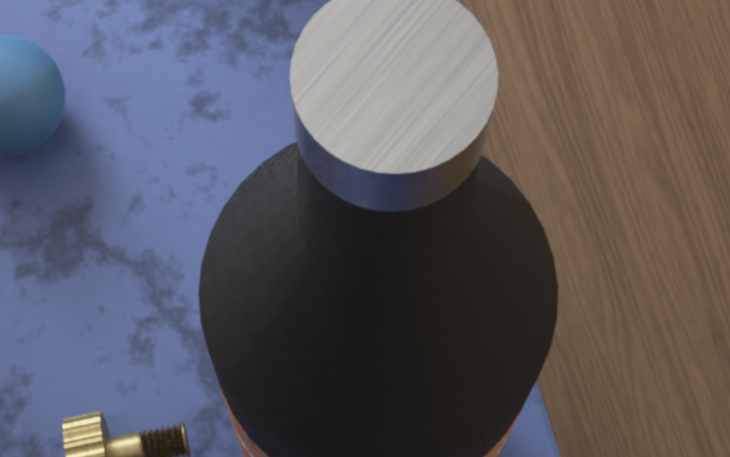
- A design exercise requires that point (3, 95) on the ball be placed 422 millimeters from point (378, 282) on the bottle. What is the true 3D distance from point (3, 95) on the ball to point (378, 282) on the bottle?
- ~267 millimeters.
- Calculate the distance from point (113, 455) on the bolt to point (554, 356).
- ~841 millimeters.
